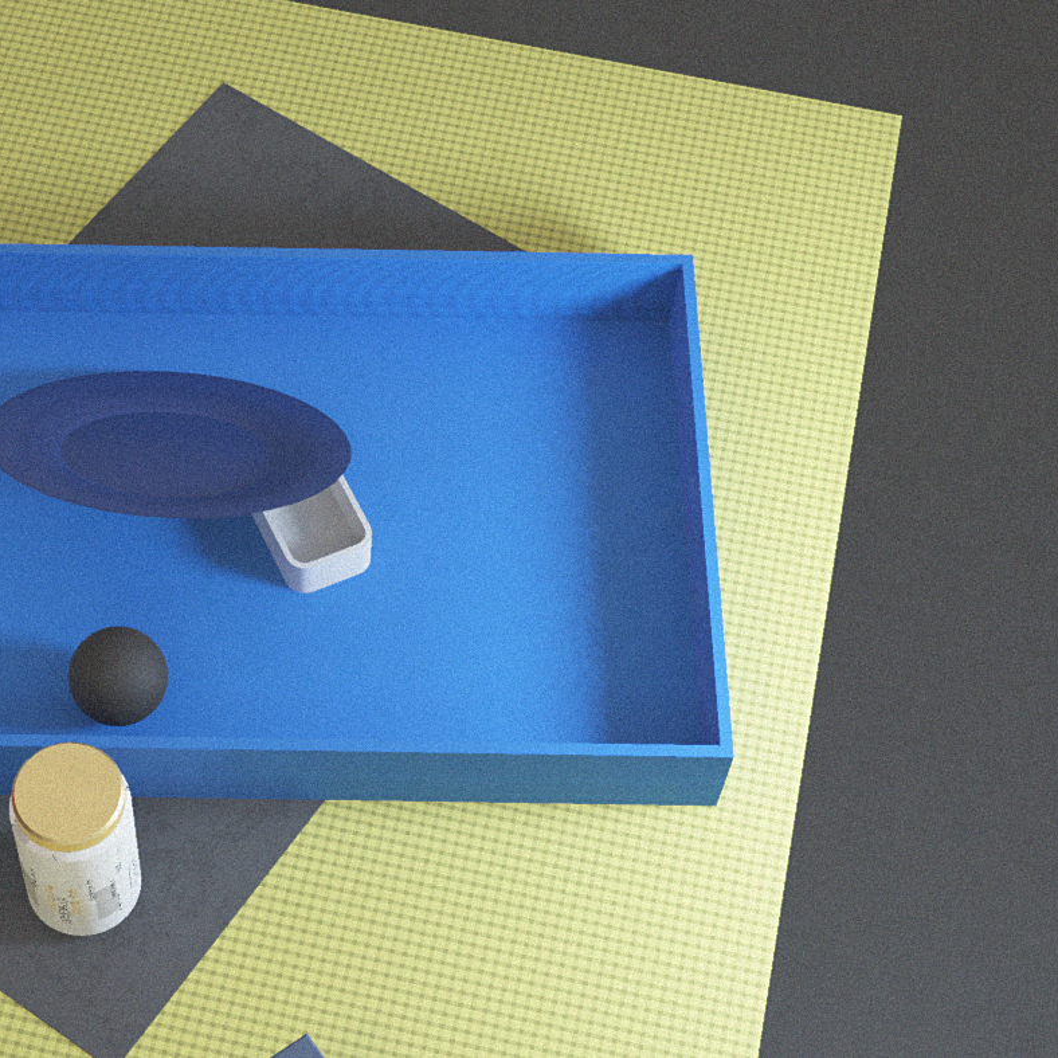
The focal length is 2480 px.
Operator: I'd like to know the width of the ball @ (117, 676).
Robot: roughly 0.06 meters
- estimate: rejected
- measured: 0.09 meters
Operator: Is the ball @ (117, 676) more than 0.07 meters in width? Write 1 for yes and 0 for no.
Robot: 1
